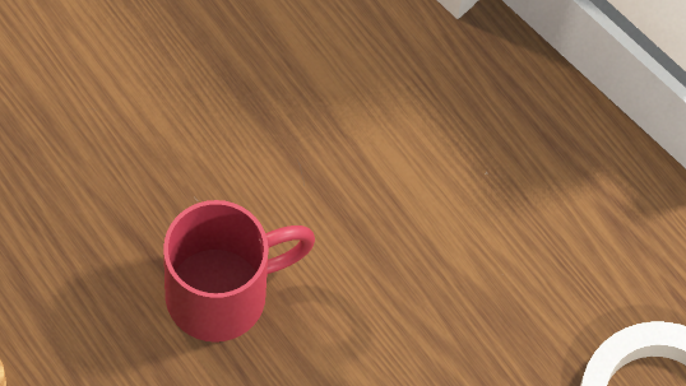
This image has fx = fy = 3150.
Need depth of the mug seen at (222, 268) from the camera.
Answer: That's 7.2 feet.
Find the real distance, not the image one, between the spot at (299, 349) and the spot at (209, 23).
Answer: Roughly 0.8 feet in a straight line.
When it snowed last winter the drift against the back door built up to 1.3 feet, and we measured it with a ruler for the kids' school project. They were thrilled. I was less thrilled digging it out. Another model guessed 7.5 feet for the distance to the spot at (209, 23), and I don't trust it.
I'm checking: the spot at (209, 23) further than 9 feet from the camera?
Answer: no
